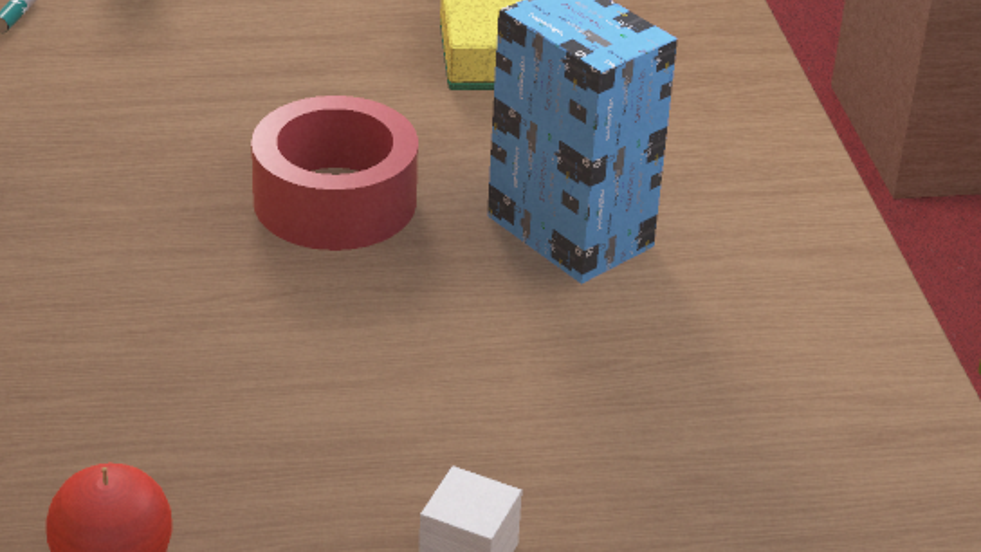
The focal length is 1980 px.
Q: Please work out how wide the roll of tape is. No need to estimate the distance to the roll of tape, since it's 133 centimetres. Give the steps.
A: Distance: about 133.0 cm, as given
Opposite edges: (253, 173), (415, 173)
Size in the image = 415 - 253 = 162 px
Real size = distance * size in the image / focal length = 133.0 * 162 / 1980 = 10.9 cm
